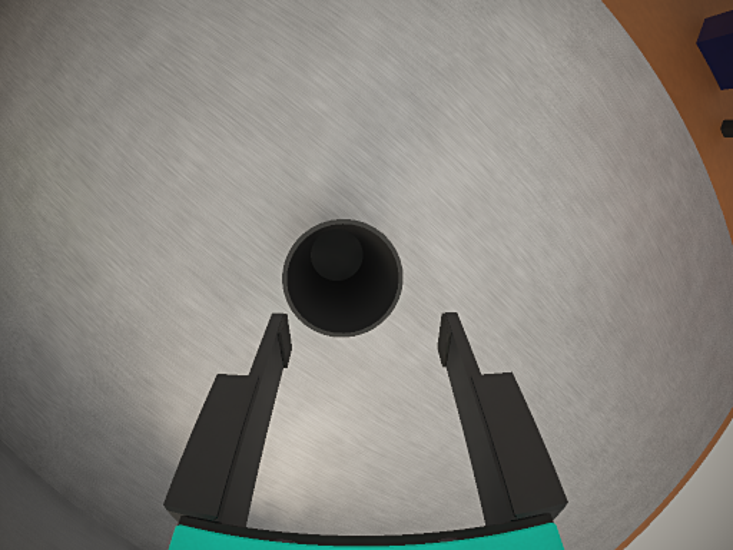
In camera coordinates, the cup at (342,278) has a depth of 13 in.
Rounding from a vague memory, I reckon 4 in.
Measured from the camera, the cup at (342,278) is 13 in away.
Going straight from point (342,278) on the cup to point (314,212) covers 3 in.
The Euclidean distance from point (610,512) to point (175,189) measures 38 in.
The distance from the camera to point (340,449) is 15 in.
